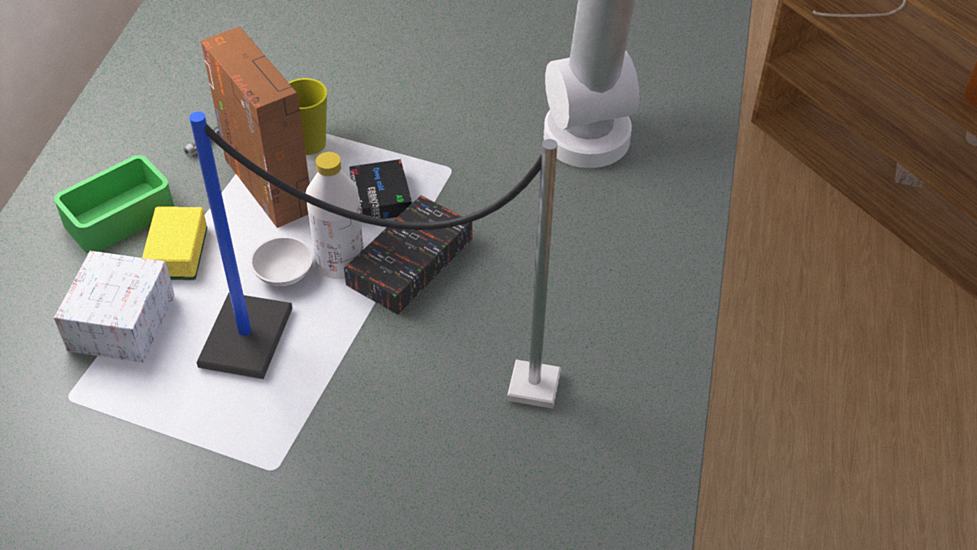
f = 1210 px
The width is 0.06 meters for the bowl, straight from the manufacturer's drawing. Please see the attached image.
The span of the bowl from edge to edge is 0.06 meters.
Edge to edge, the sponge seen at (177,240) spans 0.05 meters.
